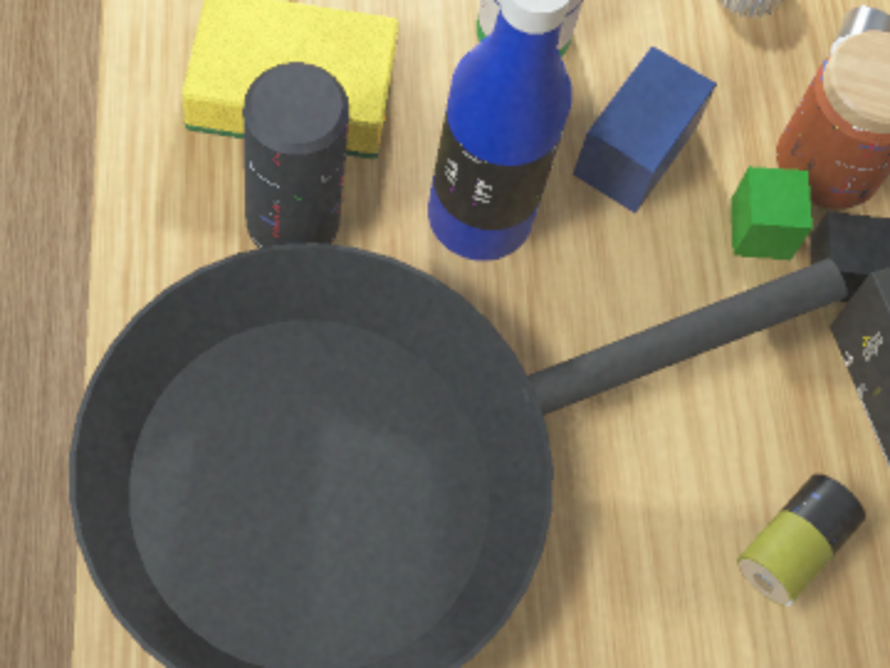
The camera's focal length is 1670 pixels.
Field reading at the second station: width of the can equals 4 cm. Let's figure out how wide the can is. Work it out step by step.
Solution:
Actual size ~ 4.0 cm, as given
No estimate is needed, so the answer is 4.0 cm.
